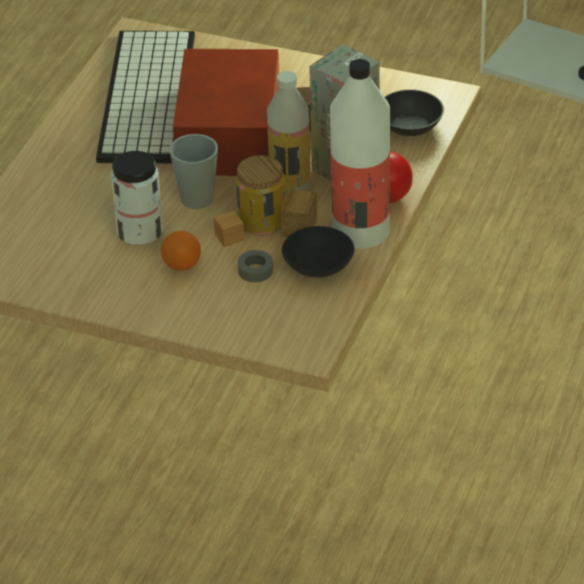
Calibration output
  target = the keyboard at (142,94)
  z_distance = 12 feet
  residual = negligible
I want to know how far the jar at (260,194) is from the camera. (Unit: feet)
11
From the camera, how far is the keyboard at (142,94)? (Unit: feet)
12
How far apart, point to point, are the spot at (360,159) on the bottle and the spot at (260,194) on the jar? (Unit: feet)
0.6
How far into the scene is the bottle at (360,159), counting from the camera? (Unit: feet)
10.7
